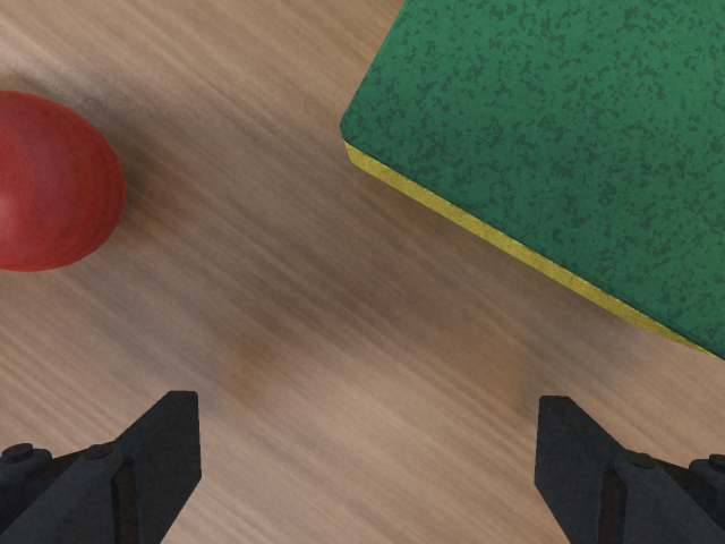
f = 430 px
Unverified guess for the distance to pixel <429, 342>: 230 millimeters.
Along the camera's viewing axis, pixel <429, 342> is 130 millimeters out.
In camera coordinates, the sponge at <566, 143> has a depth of 86 millimeters.
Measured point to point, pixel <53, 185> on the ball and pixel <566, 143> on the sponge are 107 millimeters apart.
